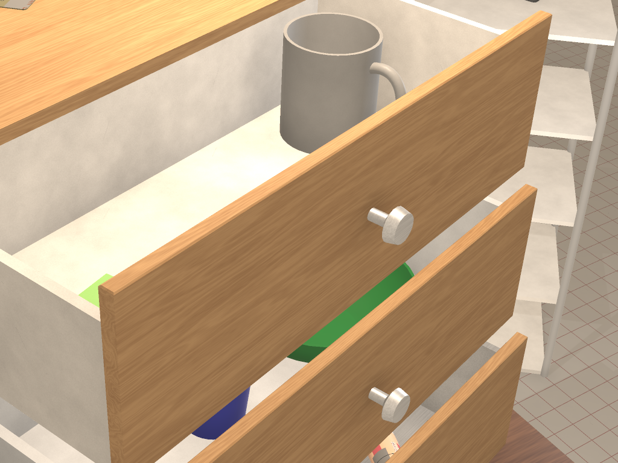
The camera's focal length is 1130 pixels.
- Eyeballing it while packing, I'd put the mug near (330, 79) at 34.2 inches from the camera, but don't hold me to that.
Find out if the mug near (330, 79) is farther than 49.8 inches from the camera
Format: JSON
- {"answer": false}
